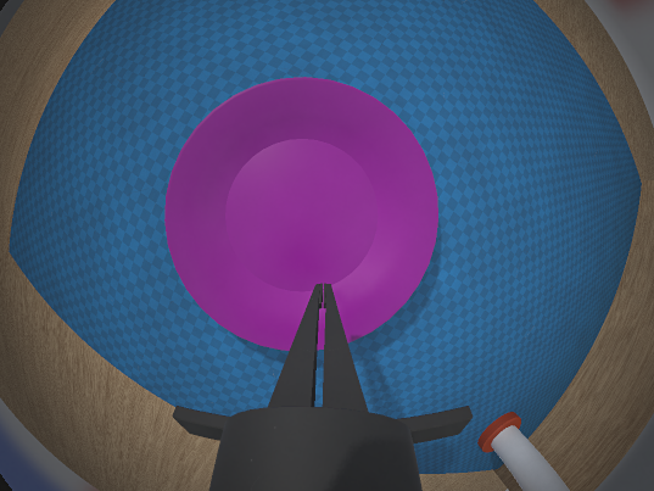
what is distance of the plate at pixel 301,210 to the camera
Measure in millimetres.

Around 212 mm.

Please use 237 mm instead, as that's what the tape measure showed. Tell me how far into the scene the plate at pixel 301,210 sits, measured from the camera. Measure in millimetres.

237 mm.

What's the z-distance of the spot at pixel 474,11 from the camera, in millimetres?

Around 217 mm.

